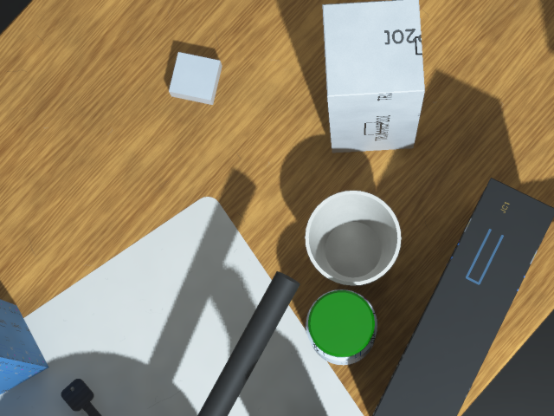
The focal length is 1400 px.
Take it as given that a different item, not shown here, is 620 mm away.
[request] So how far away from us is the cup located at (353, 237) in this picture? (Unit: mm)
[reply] The camera is 1275 mm from the cup located at (353, 237).
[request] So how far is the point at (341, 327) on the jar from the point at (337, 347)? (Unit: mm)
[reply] About 17 mm, straight-line.
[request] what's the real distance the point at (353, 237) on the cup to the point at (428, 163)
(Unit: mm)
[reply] They're about 97 mm apart.
